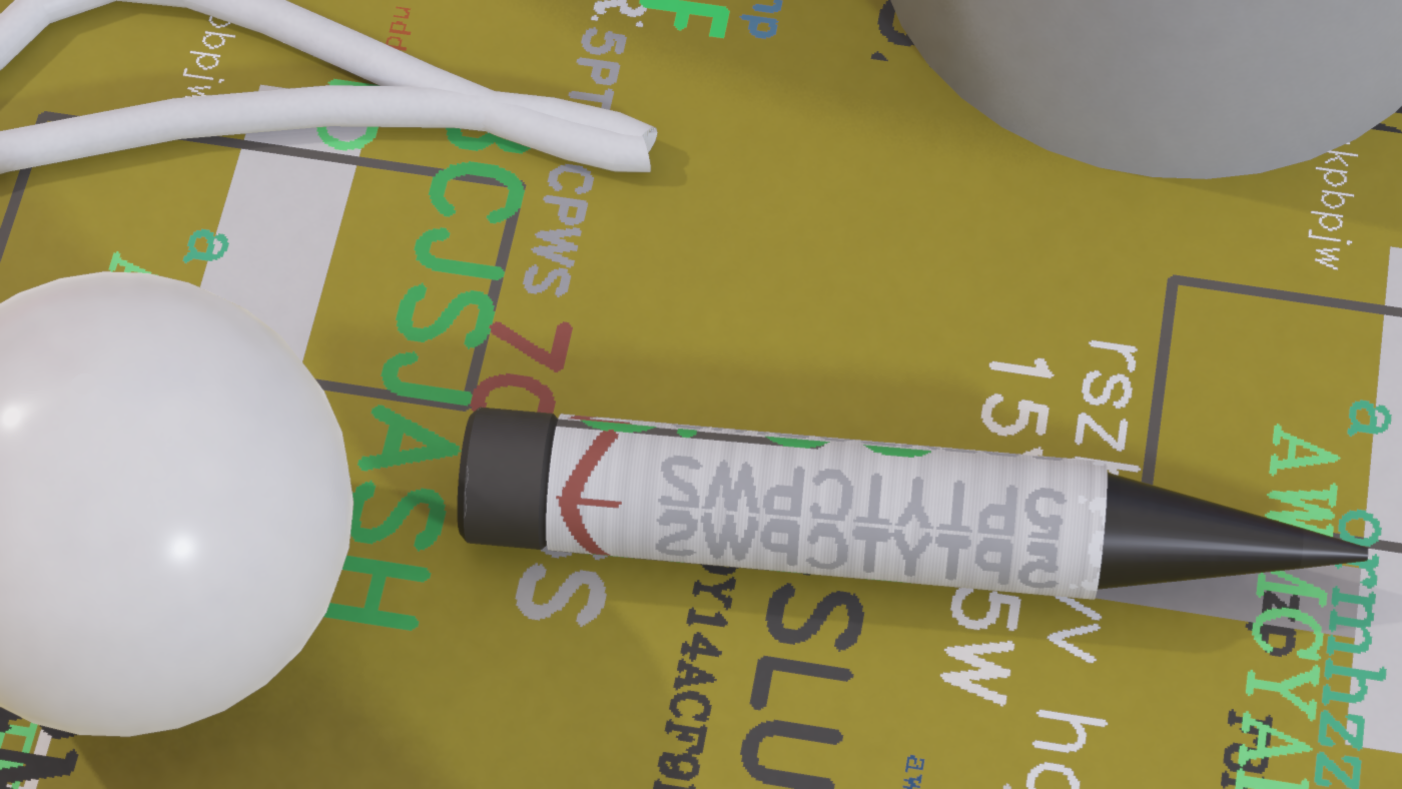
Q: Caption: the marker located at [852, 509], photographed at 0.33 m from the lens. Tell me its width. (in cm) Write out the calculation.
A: Depth = 33.0 cm (as stated)
Edges: (907, 581), (919, 446)
Size in the image = √((919 - 907)² + (581 - 446)²) = 136 px
Focal length ≈ 3500 px
Physical size = depth · size in the image / focal length = 33.0 · 136 / 3500 = 1.3 cm
